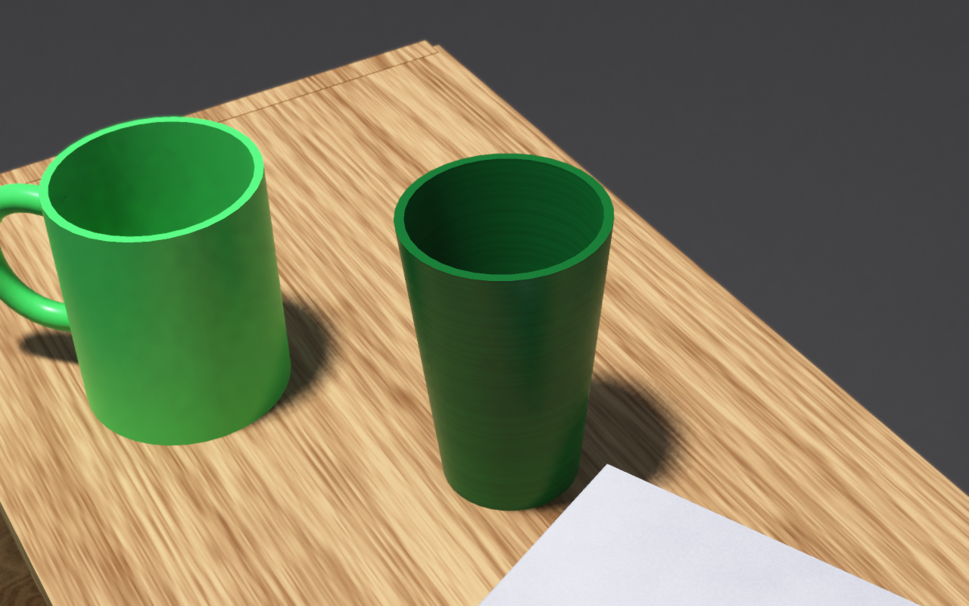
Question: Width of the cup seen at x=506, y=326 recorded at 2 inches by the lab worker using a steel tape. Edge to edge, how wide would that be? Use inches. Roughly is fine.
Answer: 2

